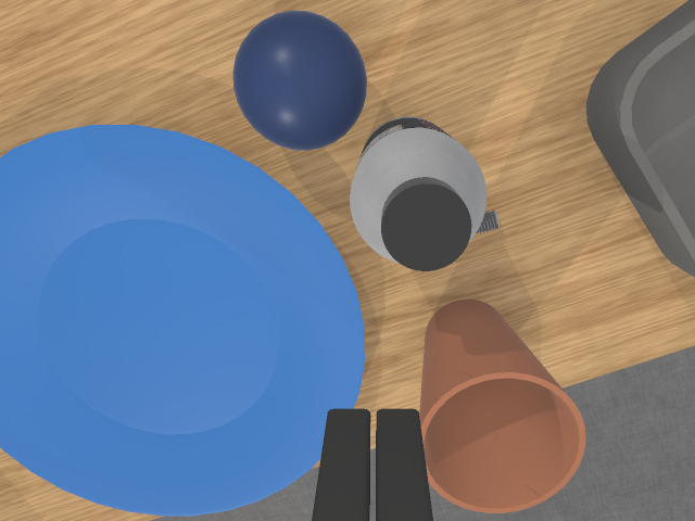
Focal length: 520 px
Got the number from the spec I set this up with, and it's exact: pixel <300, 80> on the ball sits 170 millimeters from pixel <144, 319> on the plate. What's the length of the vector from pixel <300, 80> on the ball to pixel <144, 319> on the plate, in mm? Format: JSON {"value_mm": 170}
